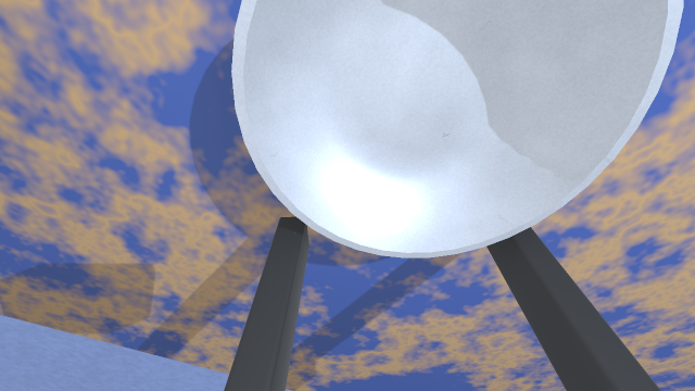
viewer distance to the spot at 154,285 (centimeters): 17
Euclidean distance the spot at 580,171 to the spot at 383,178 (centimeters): 7
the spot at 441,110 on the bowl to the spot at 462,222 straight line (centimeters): 4
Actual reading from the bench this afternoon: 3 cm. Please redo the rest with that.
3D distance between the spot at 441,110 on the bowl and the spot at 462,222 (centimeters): 3
